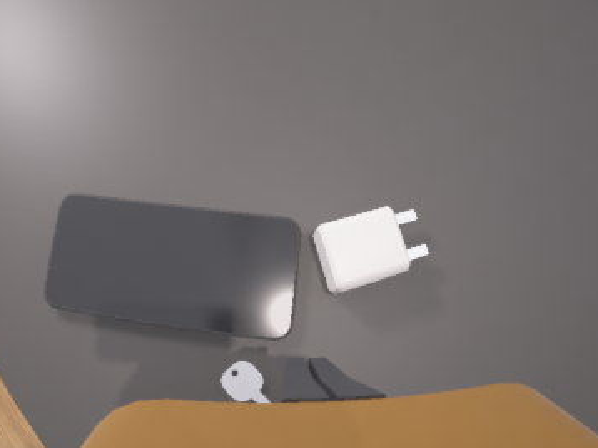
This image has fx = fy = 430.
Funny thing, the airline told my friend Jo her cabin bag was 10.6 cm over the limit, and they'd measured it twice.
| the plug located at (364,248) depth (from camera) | 23.4 cm |
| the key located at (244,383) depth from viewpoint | 23 cm |
